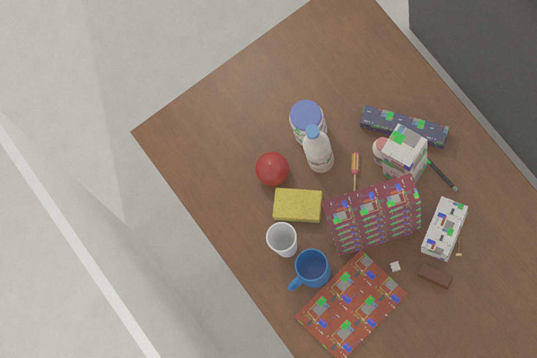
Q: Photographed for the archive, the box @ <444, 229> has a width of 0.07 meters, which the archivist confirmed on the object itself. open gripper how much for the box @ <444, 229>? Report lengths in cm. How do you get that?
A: Real size = 7.0 cm (as stated)
So the width is 7.0 cm.
